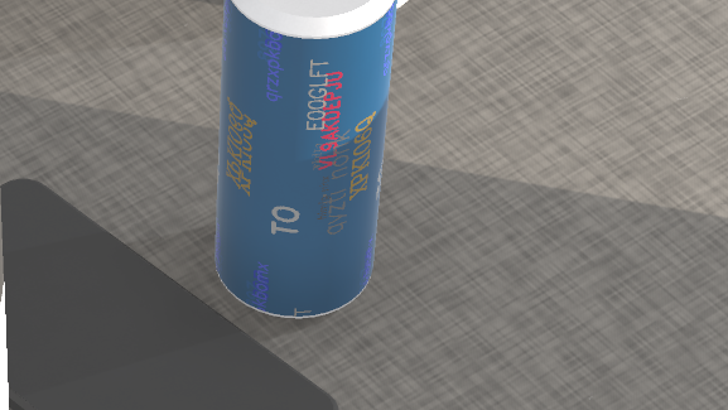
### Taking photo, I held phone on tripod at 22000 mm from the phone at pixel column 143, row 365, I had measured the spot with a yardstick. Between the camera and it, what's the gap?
I think there's been a mix-up: it looks like 969 mm, not 22000 mm.

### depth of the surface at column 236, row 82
About 931 mm

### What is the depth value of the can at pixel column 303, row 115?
About 926 mm

